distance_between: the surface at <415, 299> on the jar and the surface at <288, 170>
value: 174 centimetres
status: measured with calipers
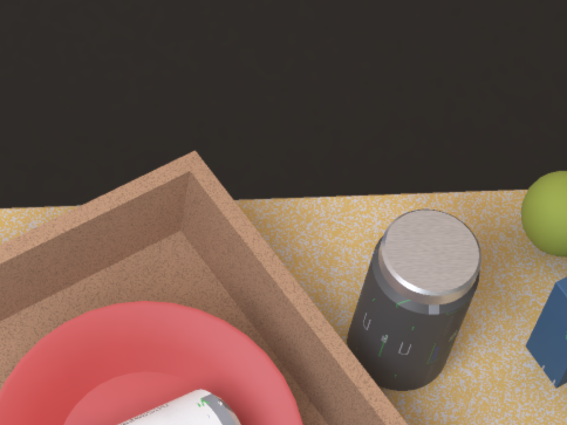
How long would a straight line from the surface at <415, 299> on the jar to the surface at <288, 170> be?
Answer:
You said it's 174 centimetres.
